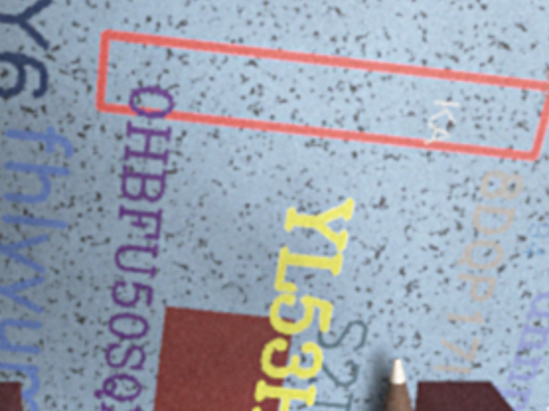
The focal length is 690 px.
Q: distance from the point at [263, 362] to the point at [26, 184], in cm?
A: around 6.8 cm
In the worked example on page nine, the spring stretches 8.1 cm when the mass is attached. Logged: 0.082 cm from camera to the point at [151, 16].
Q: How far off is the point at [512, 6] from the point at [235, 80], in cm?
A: around 5.6 cm
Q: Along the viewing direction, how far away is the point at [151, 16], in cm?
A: I think there's been a mix-up: it looks like 13.9 cm, not 0.082 cm.
